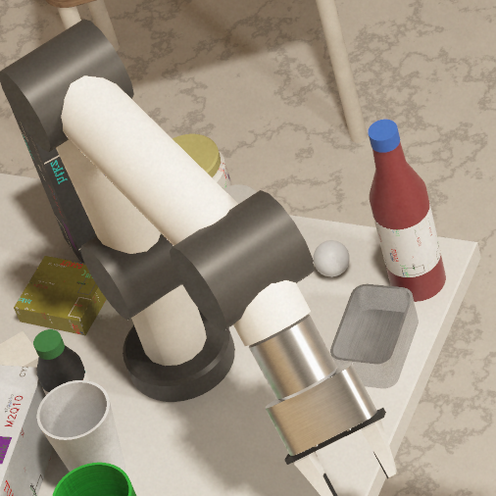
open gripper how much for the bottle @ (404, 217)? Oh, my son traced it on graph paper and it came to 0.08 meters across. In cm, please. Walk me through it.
True span ≈ 8.0 cm (given)
There's nothing to calculate: the width is 8.0 cm.
